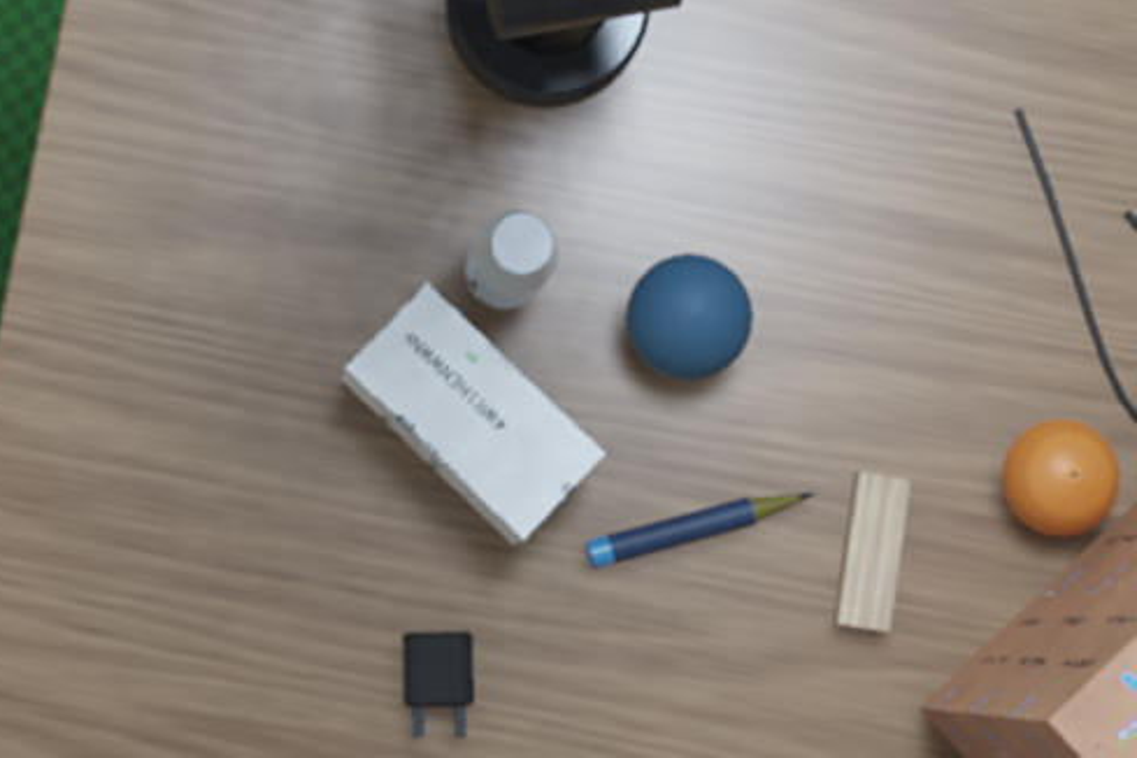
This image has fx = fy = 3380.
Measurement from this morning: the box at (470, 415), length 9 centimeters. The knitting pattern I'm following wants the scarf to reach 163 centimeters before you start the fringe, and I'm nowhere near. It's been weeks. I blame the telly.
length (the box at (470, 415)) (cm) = 9
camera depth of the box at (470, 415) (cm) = 126
